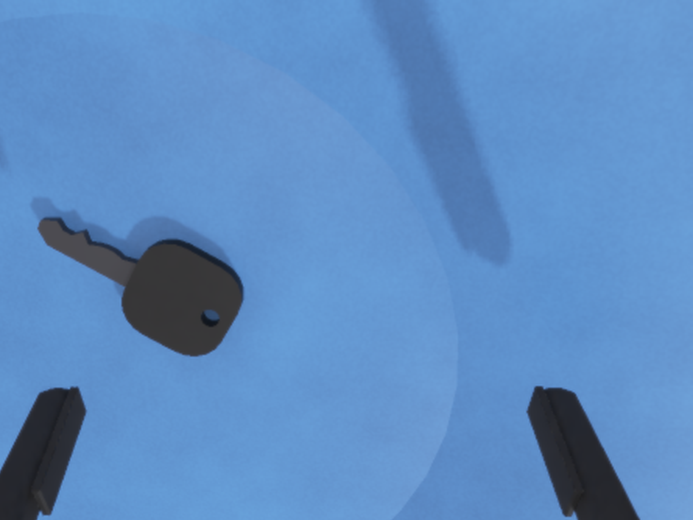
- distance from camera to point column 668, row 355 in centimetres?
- 12.2 cm
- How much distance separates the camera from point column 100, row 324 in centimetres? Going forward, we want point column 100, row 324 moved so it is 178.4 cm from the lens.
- 13.7 cm
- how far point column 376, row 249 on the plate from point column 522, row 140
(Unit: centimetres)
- 3.4 cm
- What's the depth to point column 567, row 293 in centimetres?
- 12.4 cm
